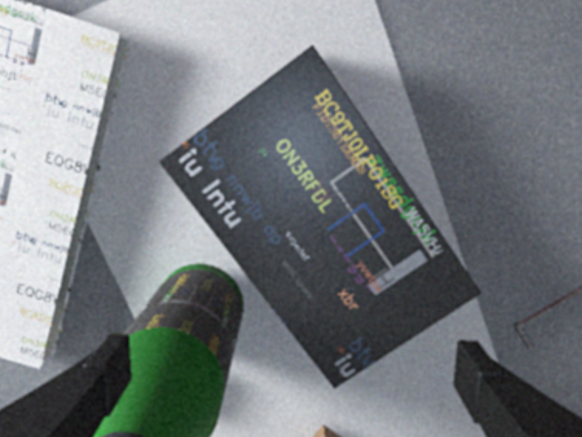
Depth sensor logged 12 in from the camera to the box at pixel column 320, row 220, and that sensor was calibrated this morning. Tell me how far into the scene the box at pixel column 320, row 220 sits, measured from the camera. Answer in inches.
12 in
